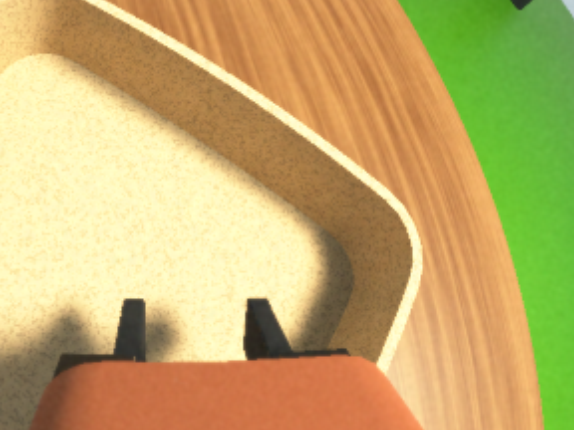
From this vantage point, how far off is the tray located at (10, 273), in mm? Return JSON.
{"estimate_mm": 144}

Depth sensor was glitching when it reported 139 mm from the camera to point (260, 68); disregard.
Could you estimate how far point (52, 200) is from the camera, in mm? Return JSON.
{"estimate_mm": 162}

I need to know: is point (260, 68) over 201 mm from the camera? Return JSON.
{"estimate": true}

